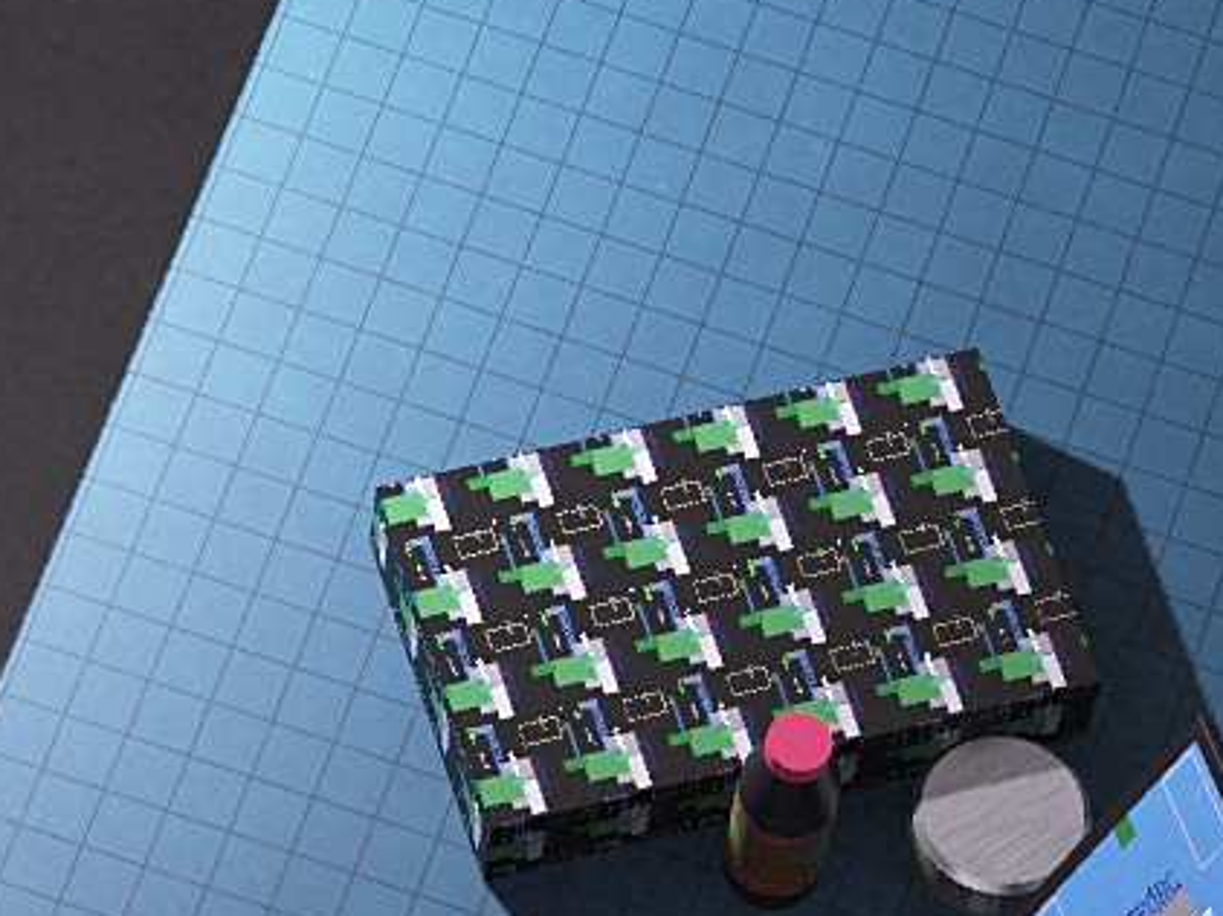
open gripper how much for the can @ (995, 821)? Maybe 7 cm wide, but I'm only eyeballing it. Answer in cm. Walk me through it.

Depth ≈ 393.6 cm
Edges: (928, 885), (1052, 750)
Size in pixels = √((1052 − 928)² + (885 − 750)²) = 183 px
Focal length ≈ 8410 px
Actual size = depth × size in pixels ÷ focal length = 393.6 × 183 ÷ 8410 = 8.6 cm
